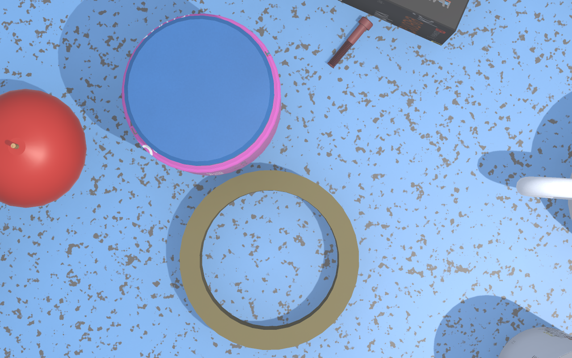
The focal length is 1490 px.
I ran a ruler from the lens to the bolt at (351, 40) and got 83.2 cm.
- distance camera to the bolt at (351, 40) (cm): 83.2
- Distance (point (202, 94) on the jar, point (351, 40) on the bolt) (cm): 13.6
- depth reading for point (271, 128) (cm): 74.5
